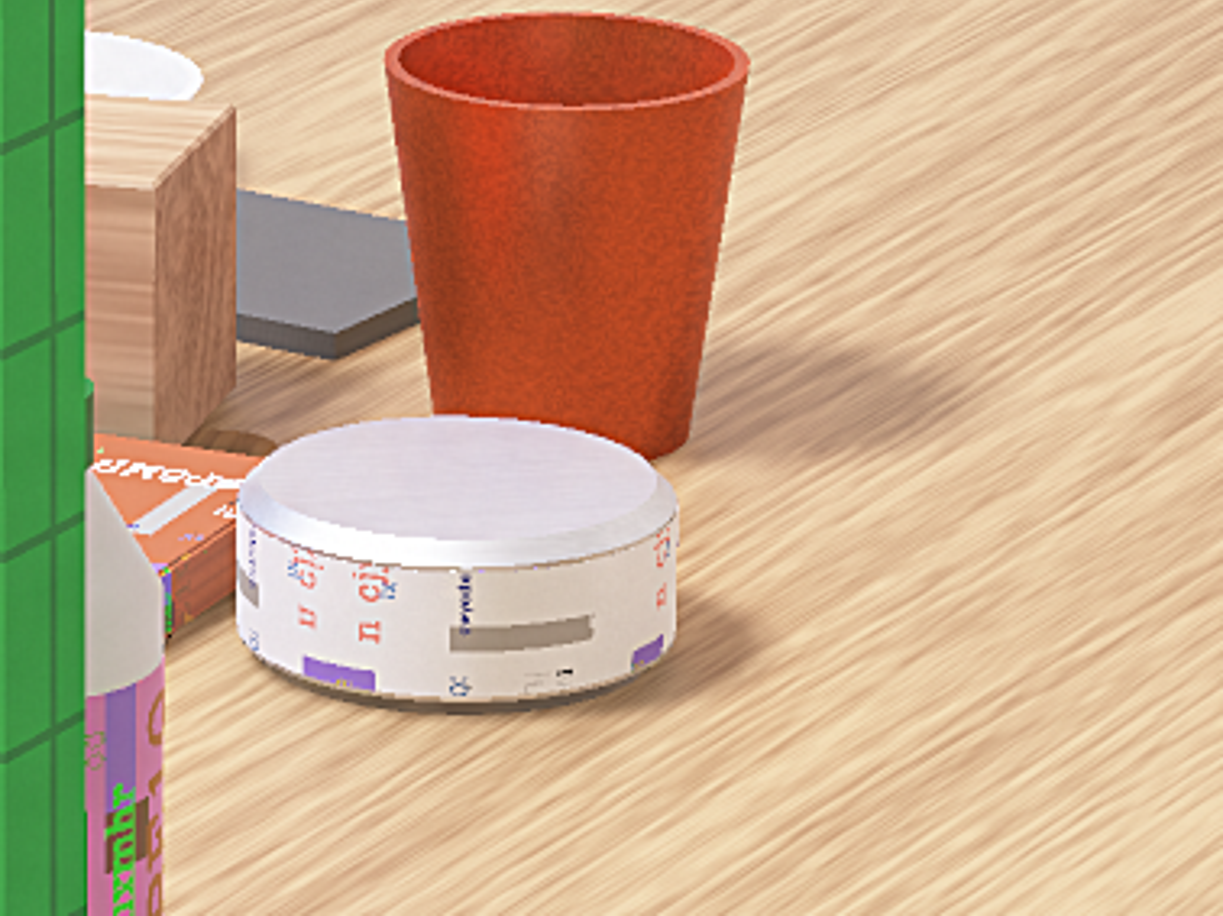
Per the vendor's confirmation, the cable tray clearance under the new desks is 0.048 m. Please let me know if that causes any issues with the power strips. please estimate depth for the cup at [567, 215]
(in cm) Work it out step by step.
Real span ~ 6.5 cm
Endpoints: (405, 198), (717, 249)
Apparent span = sqrt((717 - 405)**2 + (249 - 198)**2) = 316 px
Focal length ~ 9670 px
Depth = focal length * real span / apparent span = 9670 * 6.5 / 316 = 198.9 cm
